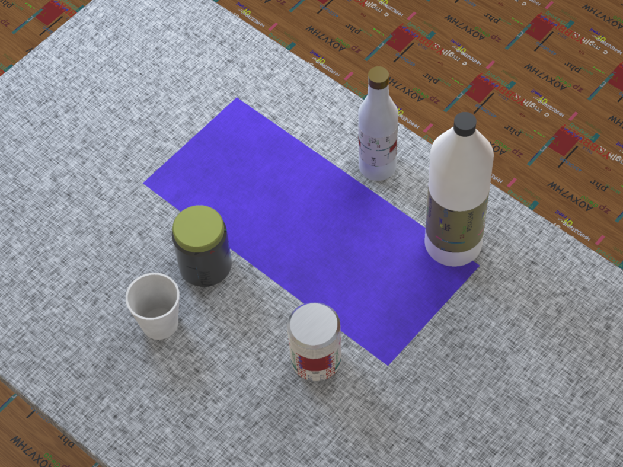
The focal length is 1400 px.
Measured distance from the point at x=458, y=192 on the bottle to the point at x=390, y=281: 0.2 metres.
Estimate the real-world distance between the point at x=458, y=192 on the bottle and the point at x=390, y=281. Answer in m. Straight line: 0.2 metres.
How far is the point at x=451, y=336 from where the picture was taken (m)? Depth: 1.84 metres.
